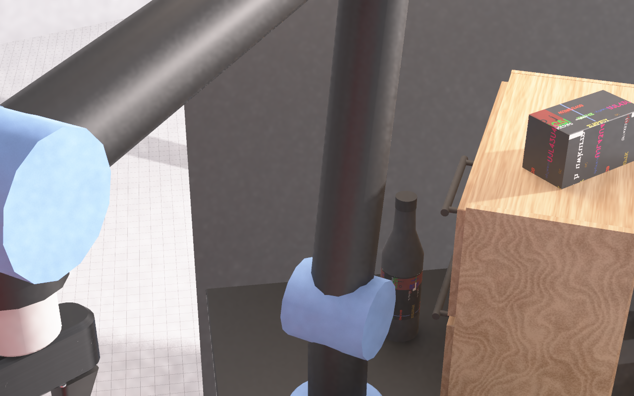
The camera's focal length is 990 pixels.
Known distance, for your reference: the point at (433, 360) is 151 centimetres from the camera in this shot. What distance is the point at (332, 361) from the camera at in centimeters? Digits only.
127.8
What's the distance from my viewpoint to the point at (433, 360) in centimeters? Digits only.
151
